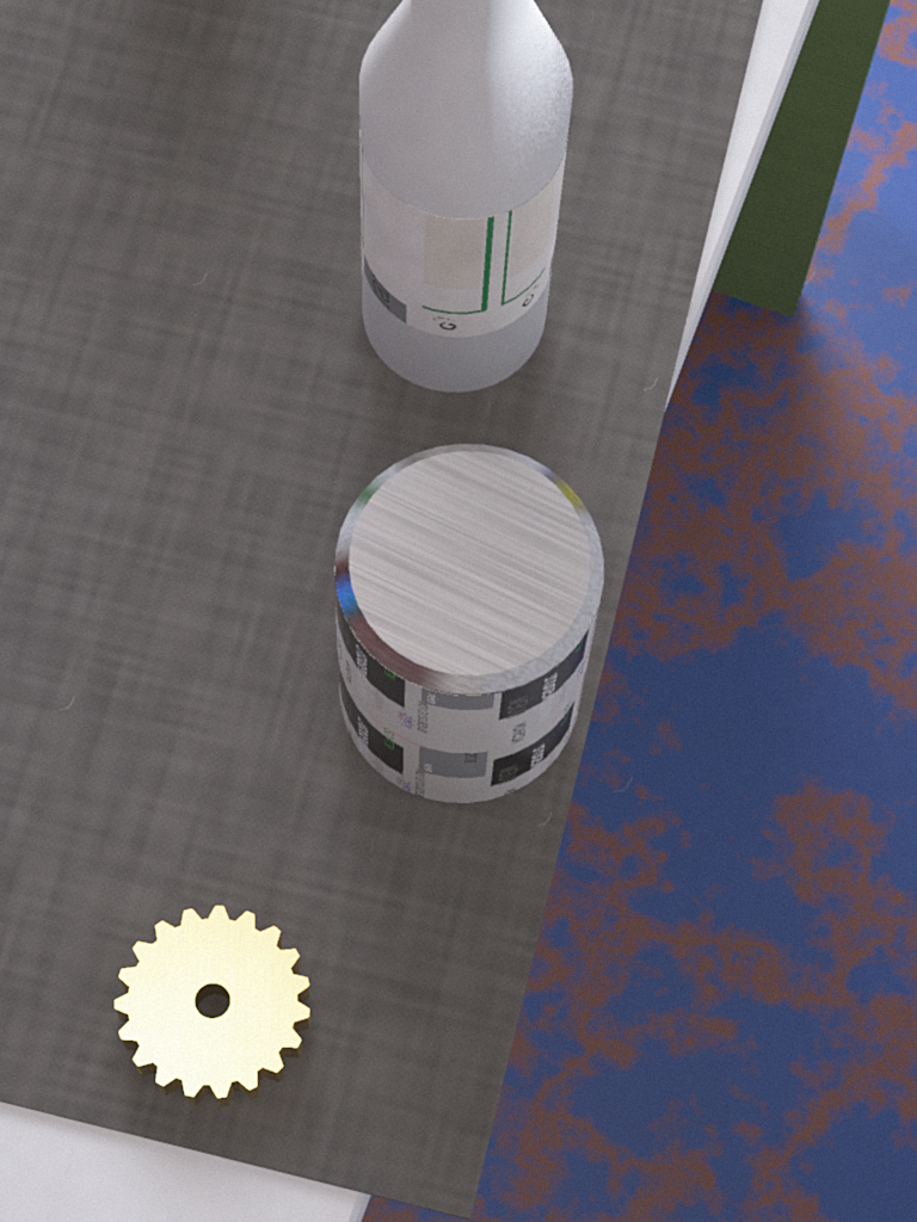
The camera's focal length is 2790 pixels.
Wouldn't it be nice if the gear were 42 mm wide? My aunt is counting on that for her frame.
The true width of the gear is 53 mm.
